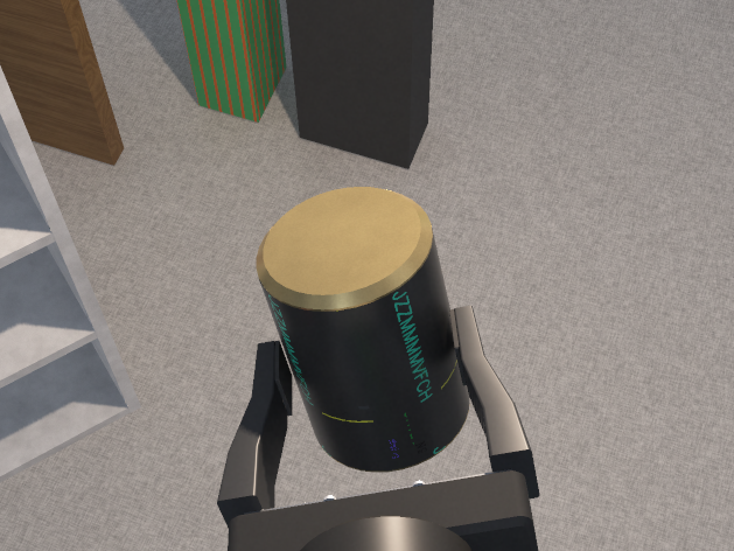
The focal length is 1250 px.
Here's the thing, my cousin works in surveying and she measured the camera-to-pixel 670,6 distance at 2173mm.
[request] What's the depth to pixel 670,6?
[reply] 2173mm
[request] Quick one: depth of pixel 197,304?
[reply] 1888mm
